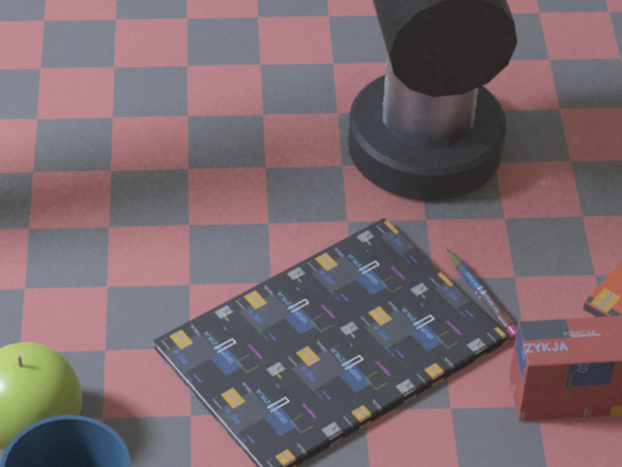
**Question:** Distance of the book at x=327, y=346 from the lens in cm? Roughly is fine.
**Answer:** 127

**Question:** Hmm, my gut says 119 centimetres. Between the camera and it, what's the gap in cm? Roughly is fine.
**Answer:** 127

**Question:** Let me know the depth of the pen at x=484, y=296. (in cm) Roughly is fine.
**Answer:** 131

